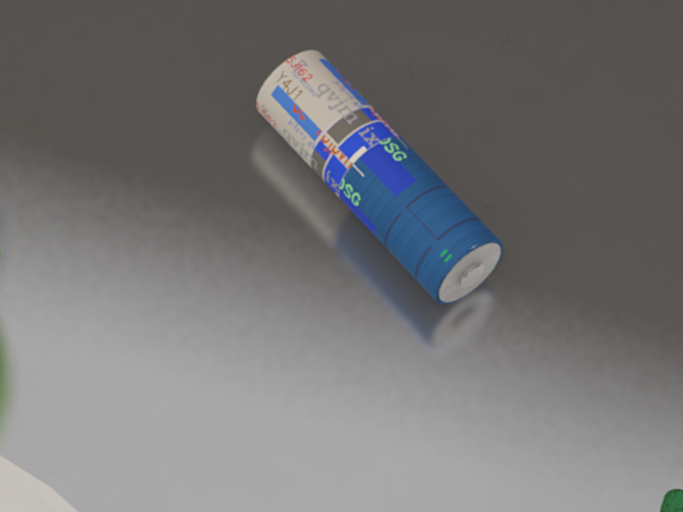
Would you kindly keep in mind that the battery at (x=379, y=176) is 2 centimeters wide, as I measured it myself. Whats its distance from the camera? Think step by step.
Physical size ≈ 2.0 cm (your figure)
Endpoints: (347, 205), (409, 146)
Size in pixels = √((409 - 347)² + (205 - 146)²) = 86 px
Focal length ≈ 3000 px
Depth = focal length × physical size / size in pixels = 3000 × 2.0 / 86 = 69.8 cm
